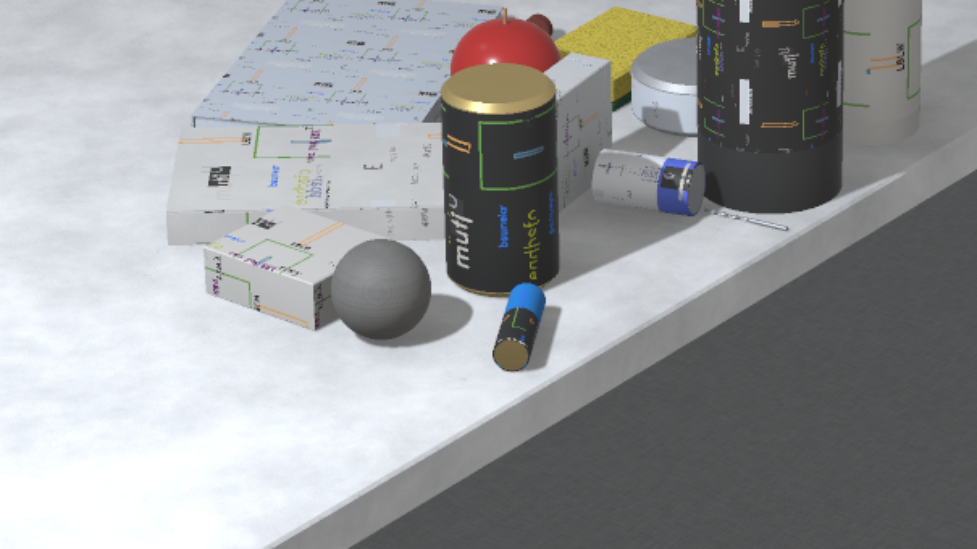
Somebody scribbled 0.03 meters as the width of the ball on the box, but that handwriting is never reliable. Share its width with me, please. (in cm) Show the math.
Distance ≈ 238.3 cm
Opposite edges: (331, 289), (430, 289)
Size in the image = 430 − 331 = 99 px
Focal length ≈ 4260 px
True size = distance × size in the image ÷ focal length = 238.3 × 99 ÷ 4260 = 5.5 cm
